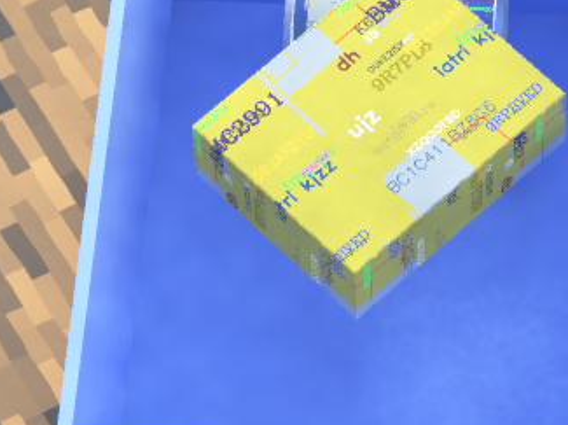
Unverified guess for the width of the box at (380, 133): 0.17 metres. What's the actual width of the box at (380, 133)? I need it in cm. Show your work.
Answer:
Depth: about 317.8 cm
Edges: (262, 233), (496, 32)
Size in the image = sqrt((496 - 262)^2 + (233 - 32)^2) = 308 px
Focal length: about 6480 px
True size = depth * size in the image / focal length = 317.8 * 308 / 6480 = 15.1 cm
